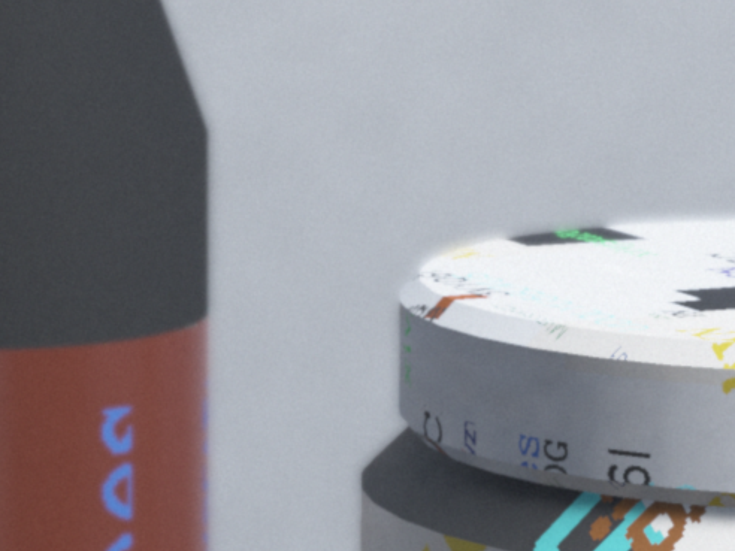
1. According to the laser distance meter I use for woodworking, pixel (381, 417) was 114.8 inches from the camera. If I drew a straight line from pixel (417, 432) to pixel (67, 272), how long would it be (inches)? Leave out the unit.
4.8
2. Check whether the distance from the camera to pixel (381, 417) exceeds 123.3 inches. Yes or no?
no
